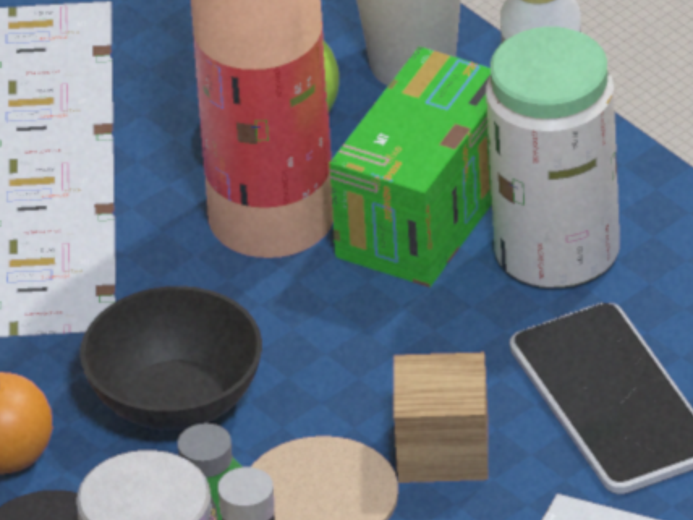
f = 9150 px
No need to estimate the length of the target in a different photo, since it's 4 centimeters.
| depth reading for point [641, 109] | 649 centimeters |
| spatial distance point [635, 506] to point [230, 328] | 27 centimeters |
